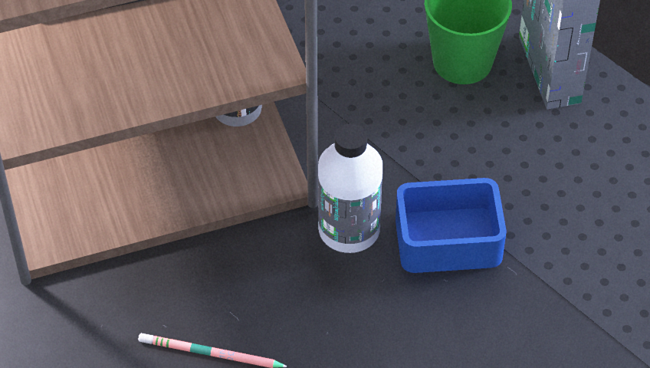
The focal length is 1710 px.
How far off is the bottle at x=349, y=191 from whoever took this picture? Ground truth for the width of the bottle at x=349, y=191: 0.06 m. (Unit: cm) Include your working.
Physical size ≈ 6.0 cm (your figure)
Endpoints: (318, 188), (381, 188)
Apparent size = 381 - 318 = 63 px
Distance = focal length × physical size / apparent size = 1710 × 6.0 / 63 = 162.9 cm
